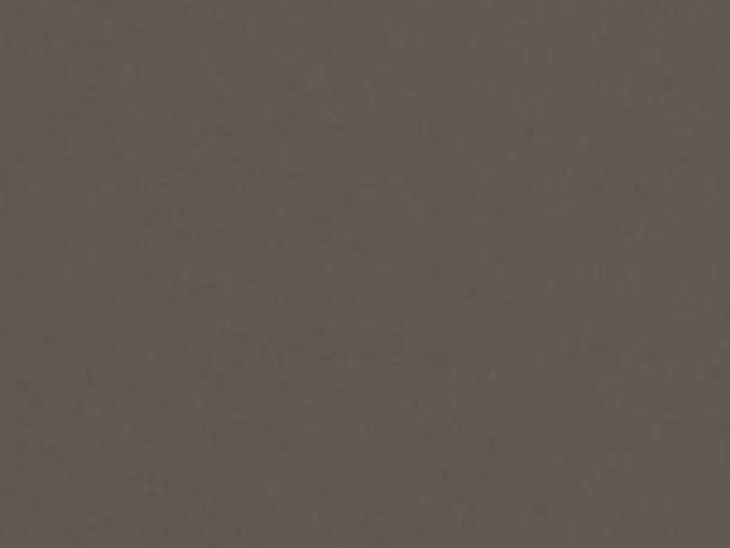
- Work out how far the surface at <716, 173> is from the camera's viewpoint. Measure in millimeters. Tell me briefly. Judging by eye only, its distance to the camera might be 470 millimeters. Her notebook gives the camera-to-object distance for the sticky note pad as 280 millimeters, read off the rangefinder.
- Depth: 372 millimeters.
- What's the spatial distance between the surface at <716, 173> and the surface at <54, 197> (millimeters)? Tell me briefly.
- Around 77 millimeters.
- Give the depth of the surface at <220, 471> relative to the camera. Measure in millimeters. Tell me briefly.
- Estimated at 327 millimeters.
